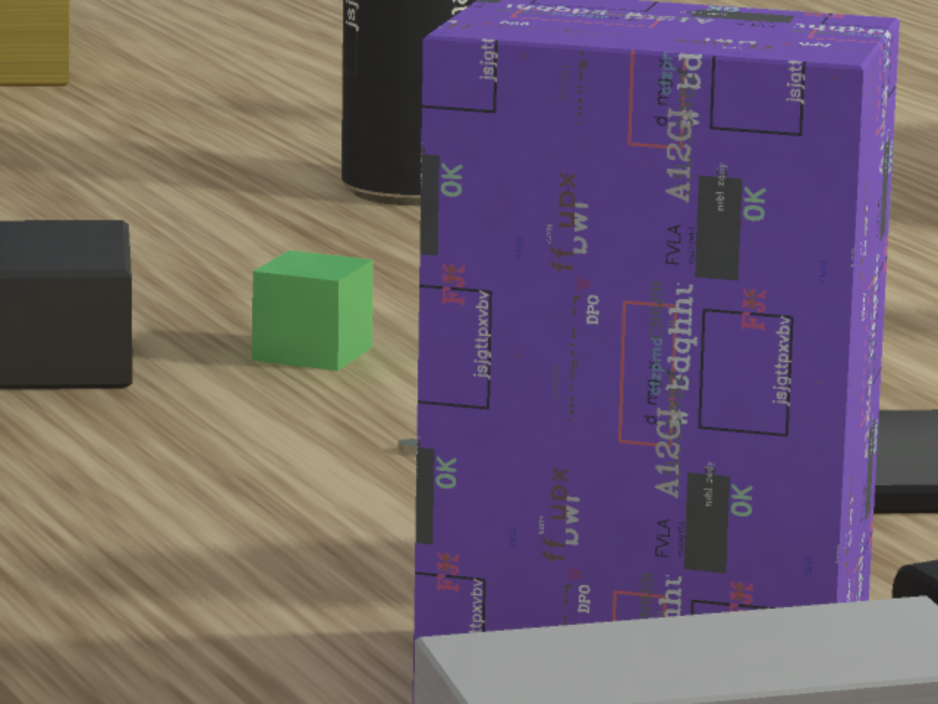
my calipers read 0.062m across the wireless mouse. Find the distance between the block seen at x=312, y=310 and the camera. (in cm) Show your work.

Real size ~ 3.9 cm
Edges: (253, 309), (372, 312)
Apparent size = sqrt((372 - 253)**2 + (312 - 309)**2) = 119 px
Focal length ~ 3530 px
Distance from the camera = focal length * real size / apparent size = 3530 * 3.9 / 119 = 115.7 cm
